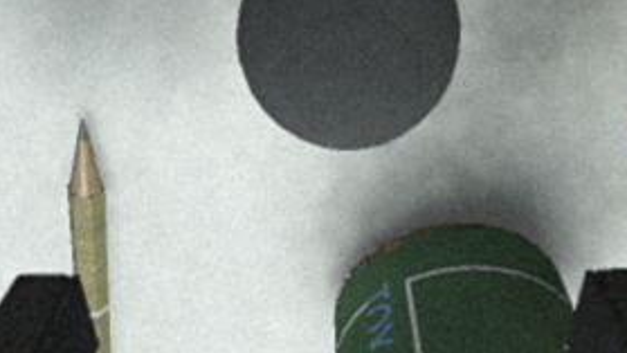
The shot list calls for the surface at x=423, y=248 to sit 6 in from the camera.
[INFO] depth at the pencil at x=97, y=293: 7.6 in
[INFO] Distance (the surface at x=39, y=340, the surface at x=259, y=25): 2.5 in
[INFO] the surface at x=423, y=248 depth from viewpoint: 7 in
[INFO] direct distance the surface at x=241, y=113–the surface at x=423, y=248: 2.2 in
